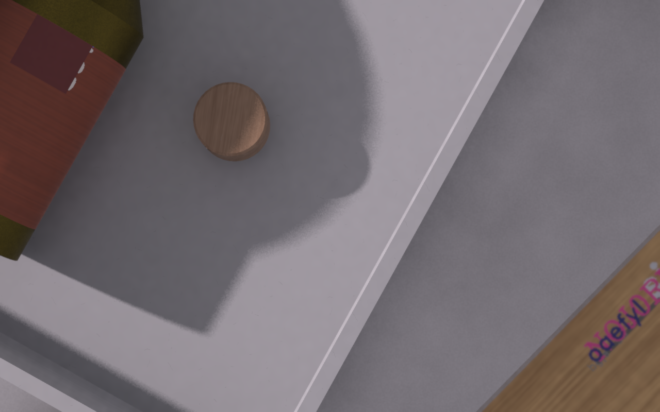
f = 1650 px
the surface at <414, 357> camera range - 28.1 inches.
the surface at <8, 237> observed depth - 26.1 inches.
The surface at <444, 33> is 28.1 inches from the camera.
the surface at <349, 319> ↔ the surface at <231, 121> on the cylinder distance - 4.1 inches.
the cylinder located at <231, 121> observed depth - 26.8 inches.
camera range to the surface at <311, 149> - 28 inches.
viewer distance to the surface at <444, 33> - 28.1 inches.
